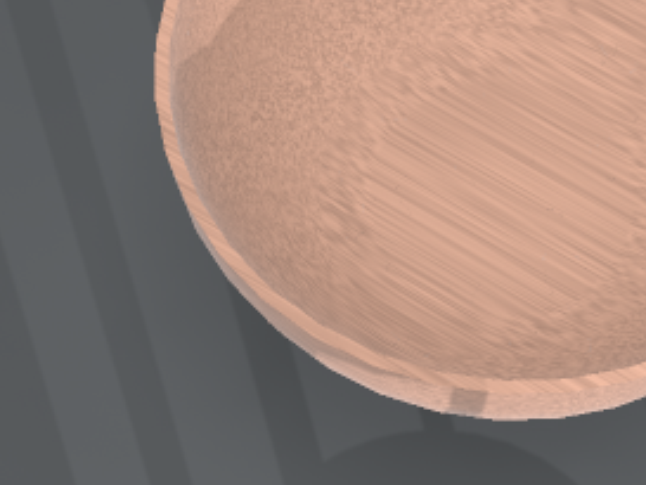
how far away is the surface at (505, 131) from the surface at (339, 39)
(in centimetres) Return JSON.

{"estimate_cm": 4.6}

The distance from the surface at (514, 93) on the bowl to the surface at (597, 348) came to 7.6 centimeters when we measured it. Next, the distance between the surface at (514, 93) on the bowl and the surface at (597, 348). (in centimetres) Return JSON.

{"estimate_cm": 7.6}

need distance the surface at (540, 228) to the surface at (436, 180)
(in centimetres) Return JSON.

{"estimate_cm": 2.9}

